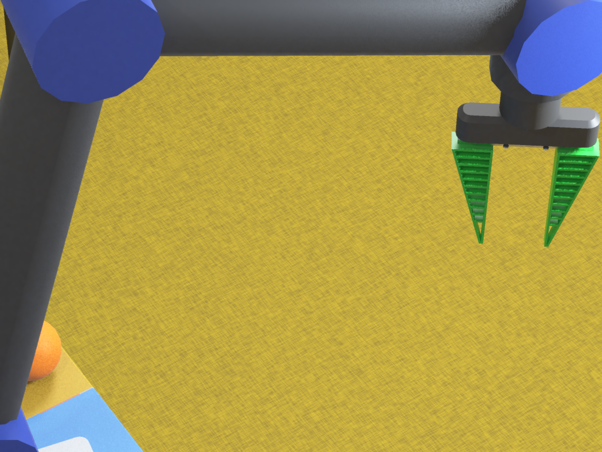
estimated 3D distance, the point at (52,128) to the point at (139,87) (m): 2.05
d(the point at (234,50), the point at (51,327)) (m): 0.59
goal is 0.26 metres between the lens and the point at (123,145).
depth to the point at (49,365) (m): 2.02
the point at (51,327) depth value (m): 2.03
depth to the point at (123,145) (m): 3.45
